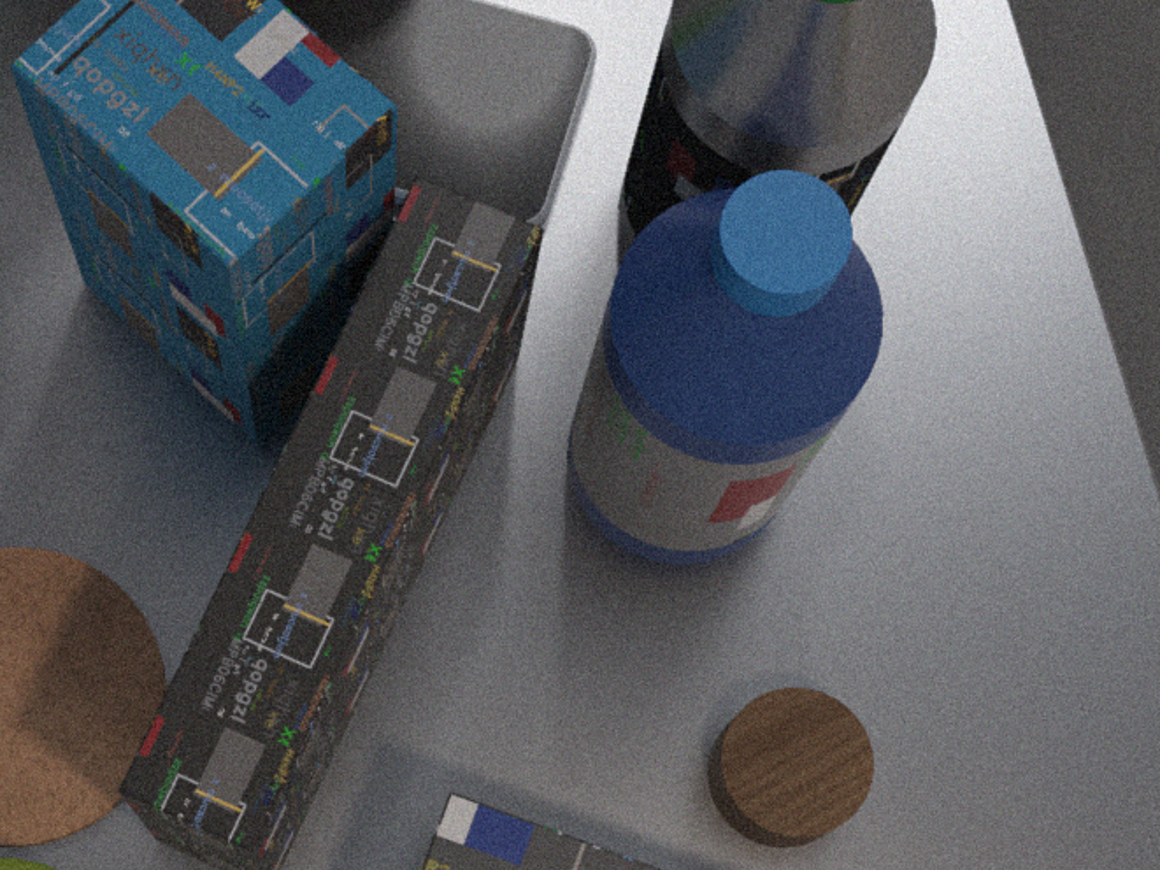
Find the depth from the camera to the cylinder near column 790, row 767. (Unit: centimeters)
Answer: 56.9 centimeters
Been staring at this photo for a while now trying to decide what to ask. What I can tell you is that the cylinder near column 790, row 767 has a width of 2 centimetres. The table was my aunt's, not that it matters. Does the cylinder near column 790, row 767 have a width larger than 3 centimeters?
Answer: no
